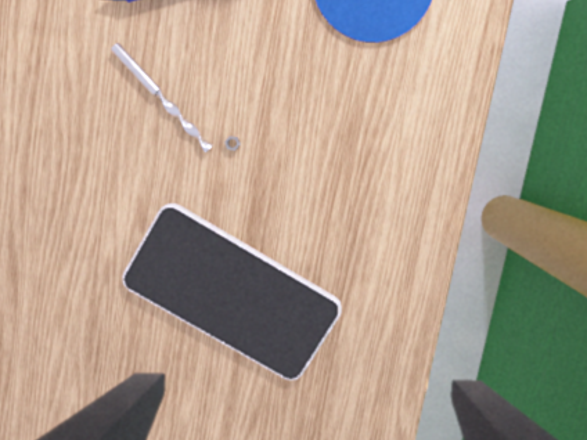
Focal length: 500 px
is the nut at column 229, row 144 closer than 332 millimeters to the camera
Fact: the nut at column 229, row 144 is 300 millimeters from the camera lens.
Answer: Yes.
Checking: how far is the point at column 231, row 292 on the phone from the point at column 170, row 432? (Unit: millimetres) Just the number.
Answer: 105
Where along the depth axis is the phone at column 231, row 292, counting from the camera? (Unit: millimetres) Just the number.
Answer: 308
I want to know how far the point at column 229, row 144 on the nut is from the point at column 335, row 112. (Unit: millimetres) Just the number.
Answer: 66
